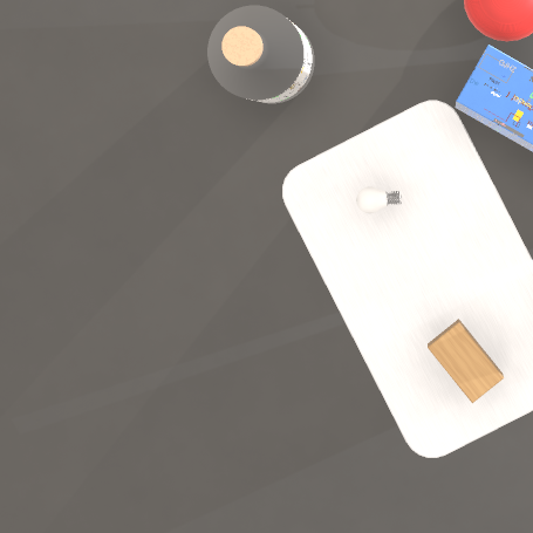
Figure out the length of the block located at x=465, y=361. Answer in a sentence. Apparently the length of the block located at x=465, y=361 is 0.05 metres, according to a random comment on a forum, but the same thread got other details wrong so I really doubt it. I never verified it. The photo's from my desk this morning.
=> The true length of the block located at x=465, y=361, not its pixel size, is 0.06 metres.
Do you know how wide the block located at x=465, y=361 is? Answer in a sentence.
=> For the block located at x=465, y=361, the width is 0.03 metres.
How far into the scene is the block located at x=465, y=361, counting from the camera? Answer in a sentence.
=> The block located at x=465, y=361 sits 1.84 metres from the camera.
